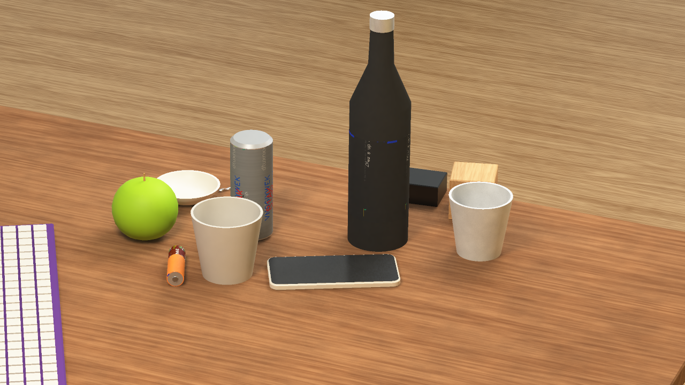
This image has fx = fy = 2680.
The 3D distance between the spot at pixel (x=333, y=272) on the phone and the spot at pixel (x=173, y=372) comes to 30 cm.
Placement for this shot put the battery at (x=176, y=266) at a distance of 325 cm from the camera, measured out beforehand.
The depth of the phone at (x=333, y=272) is 327 cm.
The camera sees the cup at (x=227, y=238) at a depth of 321 cm.
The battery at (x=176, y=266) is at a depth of 325 cm.
